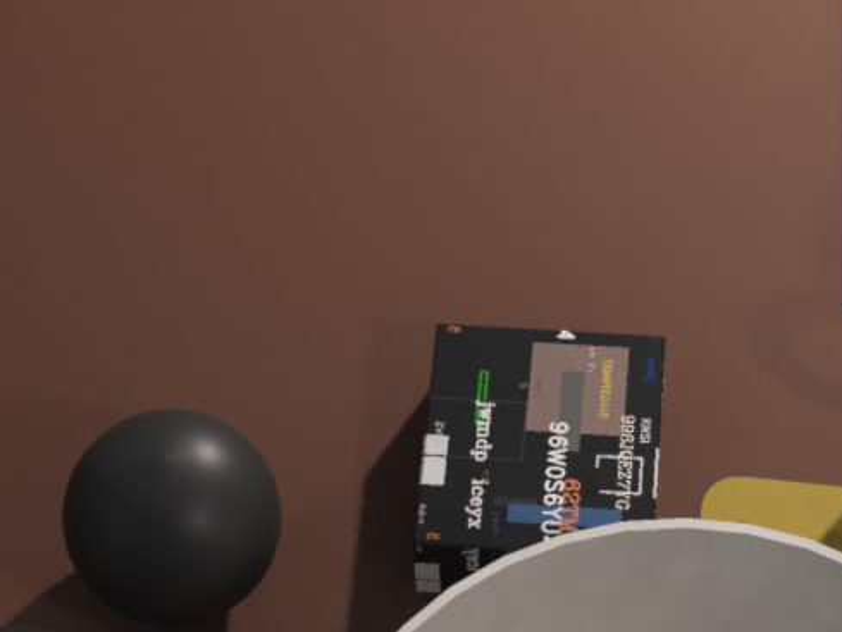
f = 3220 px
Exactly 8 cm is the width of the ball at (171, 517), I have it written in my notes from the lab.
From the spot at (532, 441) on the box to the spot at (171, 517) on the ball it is 15 cm.
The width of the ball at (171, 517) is 8 cm.
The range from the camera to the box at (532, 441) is 123 cm.
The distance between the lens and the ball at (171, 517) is 116 cm.
